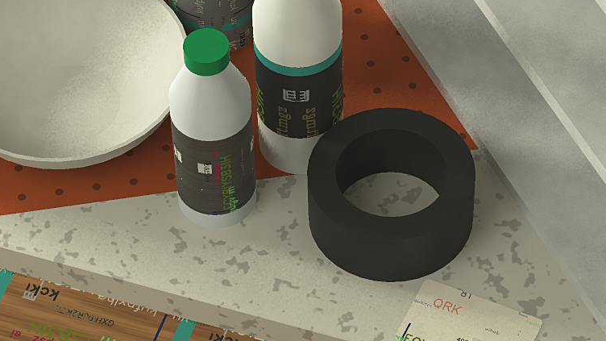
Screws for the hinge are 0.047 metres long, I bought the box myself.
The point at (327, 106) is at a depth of 1.73 metres.
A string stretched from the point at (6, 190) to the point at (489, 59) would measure 0.36 metres.
